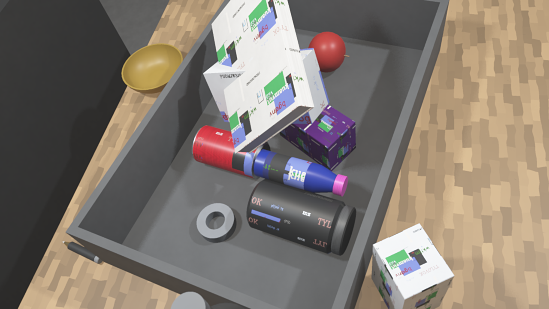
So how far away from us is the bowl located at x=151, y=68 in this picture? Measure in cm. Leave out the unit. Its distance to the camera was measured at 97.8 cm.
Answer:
97.8
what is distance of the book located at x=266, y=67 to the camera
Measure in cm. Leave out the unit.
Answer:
64.7
